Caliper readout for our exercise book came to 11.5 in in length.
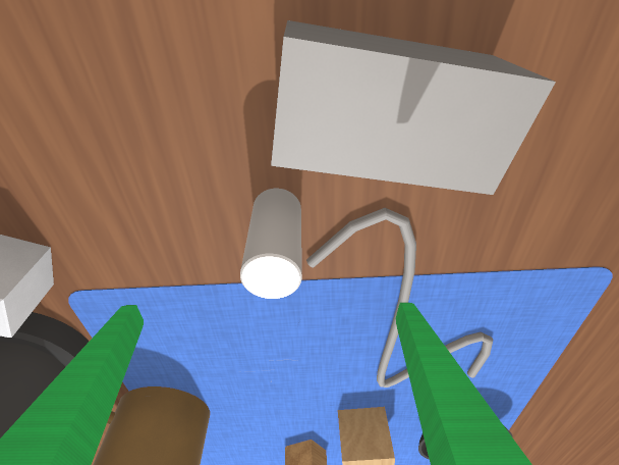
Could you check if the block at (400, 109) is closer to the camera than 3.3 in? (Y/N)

N

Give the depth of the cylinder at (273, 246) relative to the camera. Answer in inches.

5.9 in

